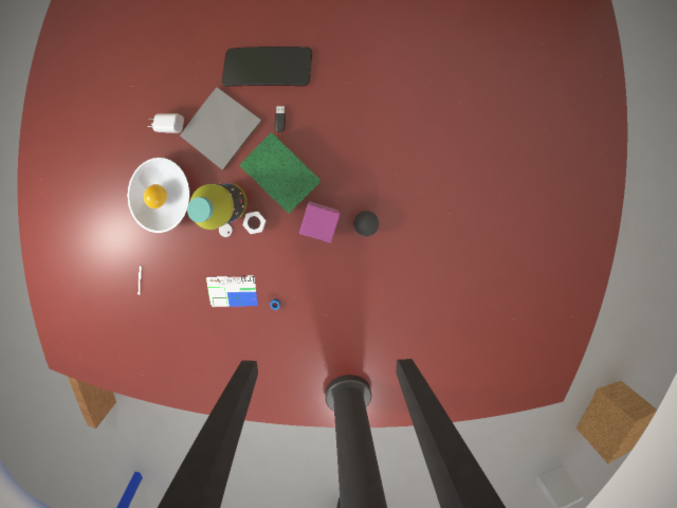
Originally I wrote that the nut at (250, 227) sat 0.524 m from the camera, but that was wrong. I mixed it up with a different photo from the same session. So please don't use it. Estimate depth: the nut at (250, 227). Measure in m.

0.46 m

